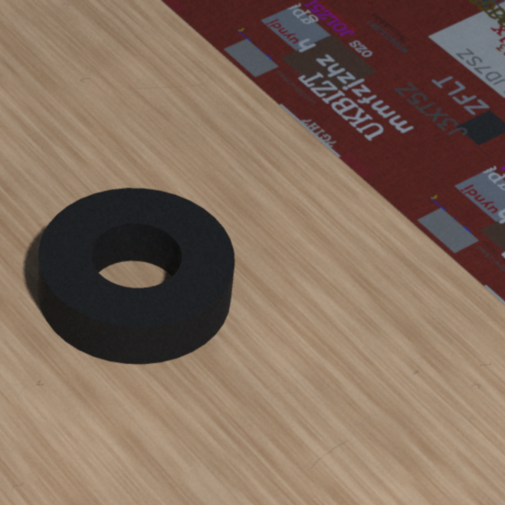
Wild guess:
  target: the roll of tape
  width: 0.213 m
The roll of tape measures 0.068 m across.
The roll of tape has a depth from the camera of 0.726 m.
